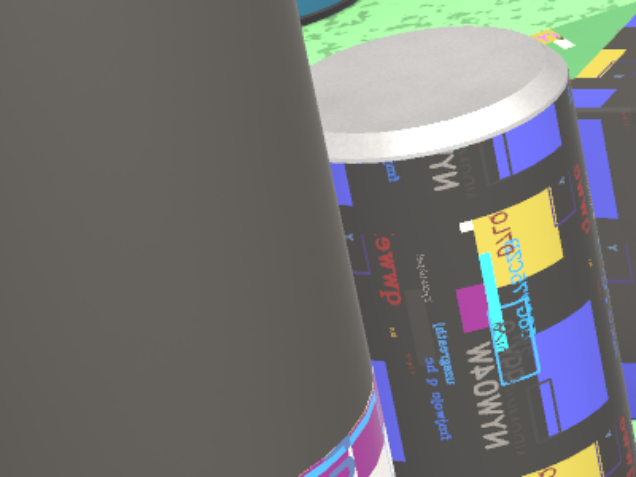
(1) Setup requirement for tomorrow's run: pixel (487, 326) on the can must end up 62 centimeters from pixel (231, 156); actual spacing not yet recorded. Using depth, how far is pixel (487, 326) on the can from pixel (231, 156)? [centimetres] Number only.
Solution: 25.2
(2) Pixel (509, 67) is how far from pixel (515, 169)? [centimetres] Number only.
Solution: 2.7
